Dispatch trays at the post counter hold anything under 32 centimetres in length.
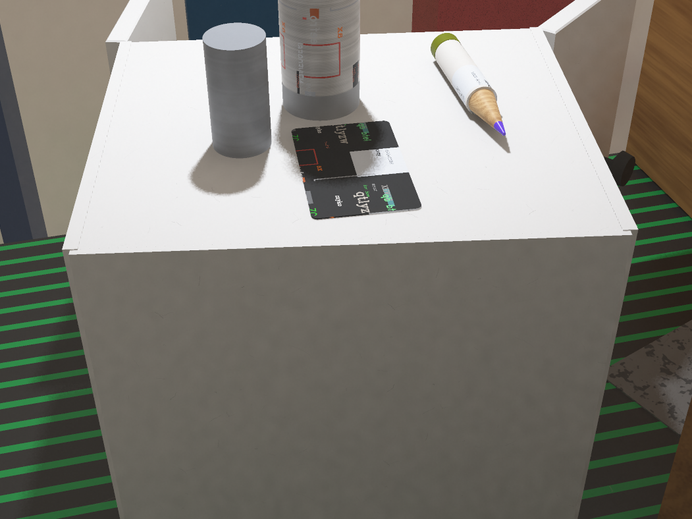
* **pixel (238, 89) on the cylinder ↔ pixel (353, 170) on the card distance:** 7.1 centimetres.
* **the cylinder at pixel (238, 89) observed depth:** 50.8 centimetres.
